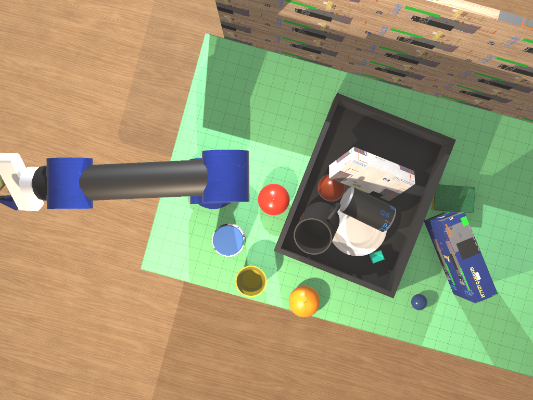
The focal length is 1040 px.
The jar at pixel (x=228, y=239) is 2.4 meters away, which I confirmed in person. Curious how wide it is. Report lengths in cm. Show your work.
Distance = 240.0 cm, as given
Edge pixels: (212, 240), (245, 240)
Apparent span = 245 − 212 = 33 px
Actual span = distance × apparent span ÷ focal length = 240.0 × 33 ÷ 1040 = 7.6 cm
